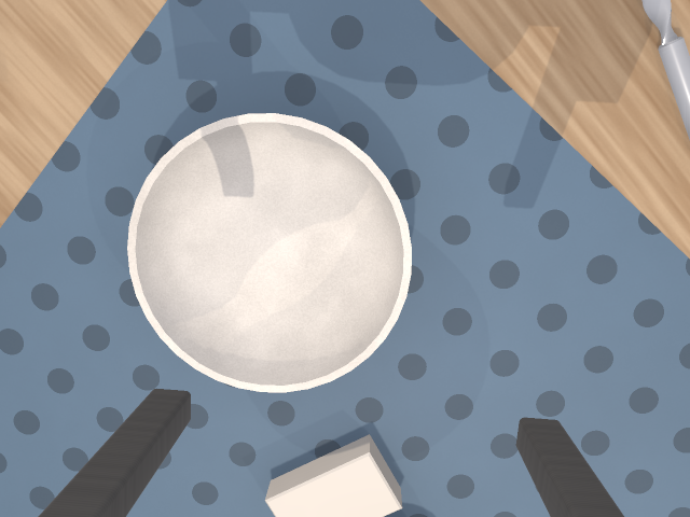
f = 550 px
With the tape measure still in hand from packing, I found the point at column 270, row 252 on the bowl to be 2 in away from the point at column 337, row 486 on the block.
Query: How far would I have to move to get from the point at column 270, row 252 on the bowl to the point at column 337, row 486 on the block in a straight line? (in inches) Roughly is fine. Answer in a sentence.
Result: Between the point at column 270, row 252 on the bowl and the point at column 337, row 486 on the block, the distance is 2 in.
